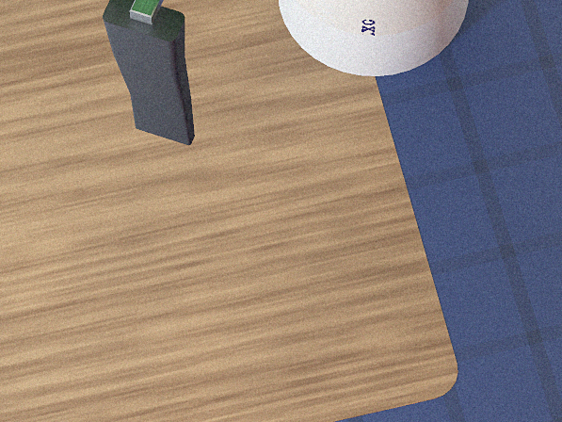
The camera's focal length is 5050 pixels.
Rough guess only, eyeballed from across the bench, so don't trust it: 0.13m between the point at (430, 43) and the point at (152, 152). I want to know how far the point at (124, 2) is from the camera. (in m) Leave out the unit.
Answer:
1.88
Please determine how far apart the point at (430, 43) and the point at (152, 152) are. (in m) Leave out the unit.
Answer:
0.14
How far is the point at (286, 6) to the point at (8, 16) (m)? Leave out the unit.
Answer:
0.13
